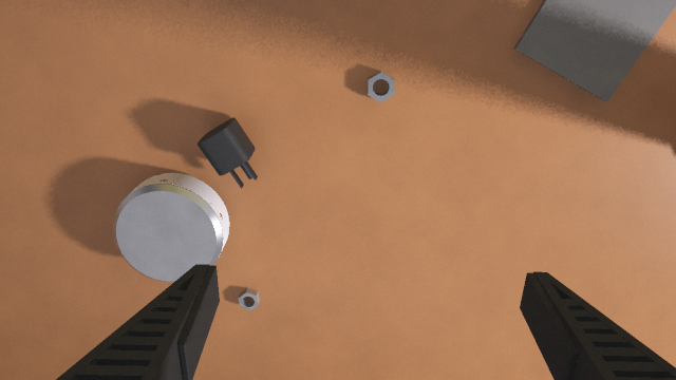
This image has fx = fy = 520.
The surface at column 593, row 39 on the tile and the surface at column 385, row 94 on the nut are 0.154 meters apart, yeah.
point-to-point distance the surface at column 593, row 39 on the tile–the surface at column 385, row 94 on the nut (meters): 0.154
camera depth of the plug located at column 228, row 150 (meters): 0.377
